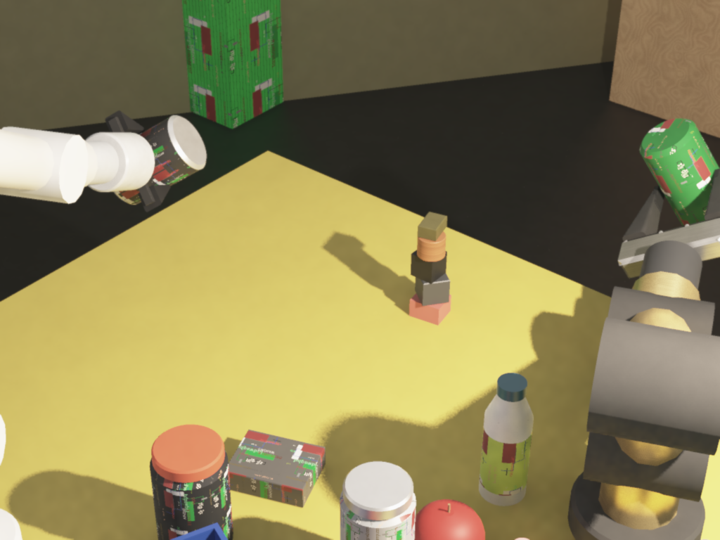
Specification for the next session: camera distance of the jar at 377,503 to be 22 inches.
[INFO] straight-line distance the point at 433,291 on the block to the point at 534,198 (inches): 72.7
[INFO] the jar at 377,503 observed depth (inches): 45.8
